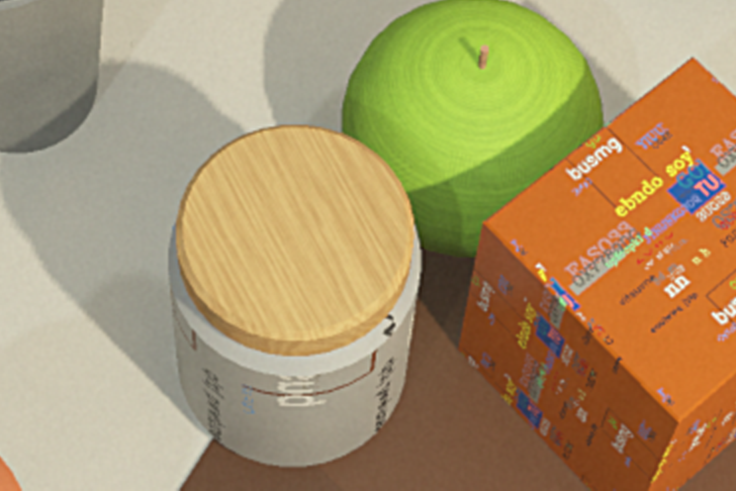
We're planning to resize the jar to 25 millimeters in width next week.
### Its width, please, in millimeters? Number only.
68

